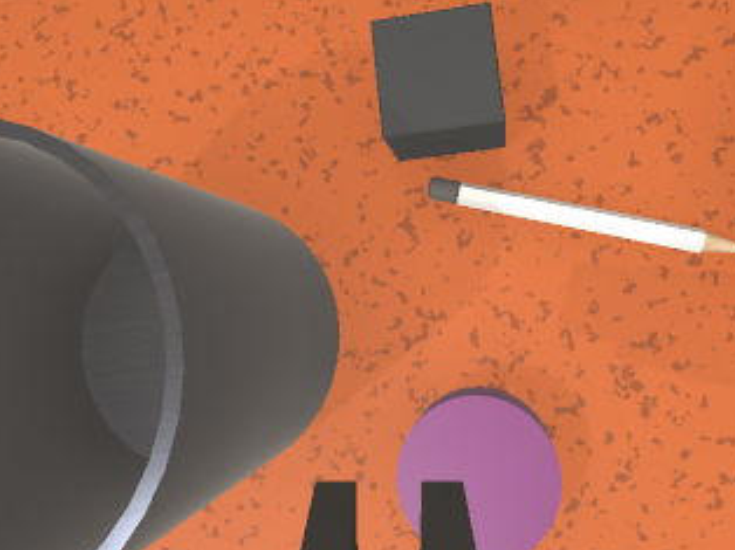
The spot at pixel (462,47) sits 179 millimetres from the camera.
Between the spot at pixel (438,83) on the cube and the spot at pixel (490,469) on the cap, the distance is 108 millimetres.
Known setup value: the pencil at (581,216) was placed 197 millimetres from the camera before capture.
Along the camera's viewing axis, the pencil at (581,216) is 197 millimetres out.
